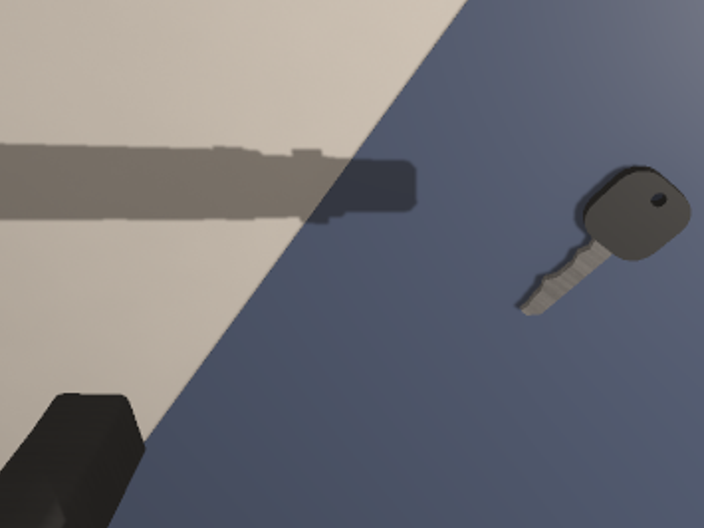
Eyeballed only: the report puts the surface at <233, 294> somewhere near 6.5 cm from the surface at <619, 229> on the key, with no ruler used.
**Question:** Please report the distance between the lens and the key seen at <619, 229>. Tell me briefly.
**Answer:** That's 15 cm.

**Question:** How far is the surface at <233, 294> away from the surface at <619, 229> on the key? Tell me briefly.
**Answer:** Looks like 11 cm.

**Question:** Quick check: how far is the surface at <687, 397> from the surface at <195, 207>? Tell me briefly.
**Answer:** ~15.7 cm

